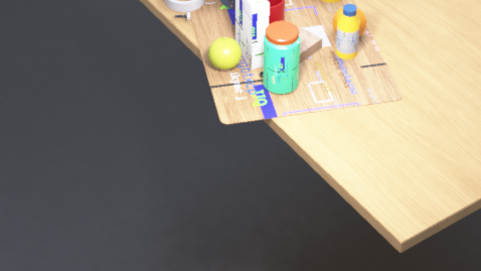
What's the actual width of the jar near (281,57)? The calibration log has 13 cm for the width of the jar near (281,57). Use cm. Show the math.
Actual size = 13.0 cm (as stated)
No estimate is needed, so the answer is 13.0 cm.
